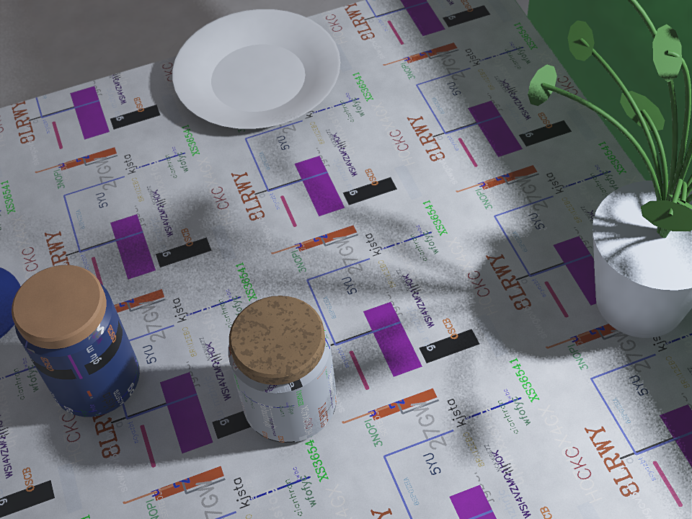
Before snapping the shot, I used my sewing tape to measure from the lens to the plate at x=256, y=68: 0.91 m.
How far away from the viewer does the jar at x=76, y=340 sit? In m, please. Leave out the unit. 0.648
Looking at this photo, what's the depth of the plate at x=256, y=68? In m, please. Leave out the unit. 0.91
